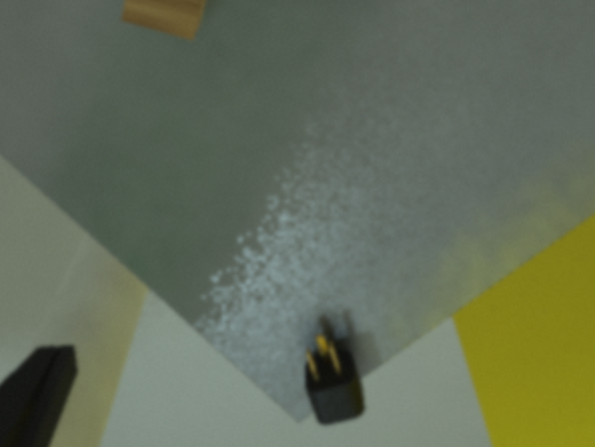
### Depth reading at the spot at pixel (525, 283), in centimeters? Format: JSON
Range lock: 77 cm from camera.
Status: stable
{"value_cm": 77}

